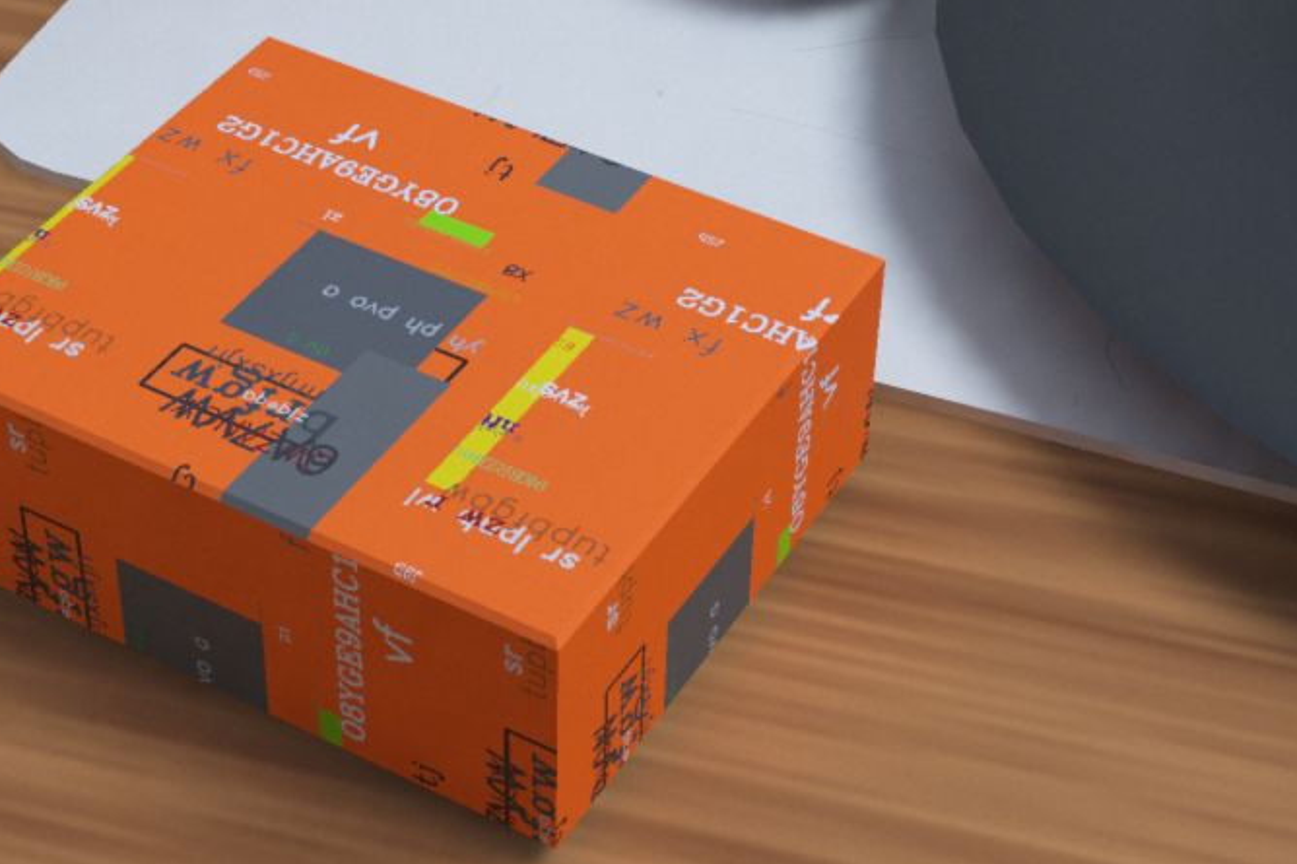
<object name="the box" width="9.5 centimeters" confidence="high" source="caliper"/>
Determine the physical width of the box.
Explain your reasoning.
Real size = 9.5 cm (as stated)
There's nothing to calculate: the width is 9.5 cm.
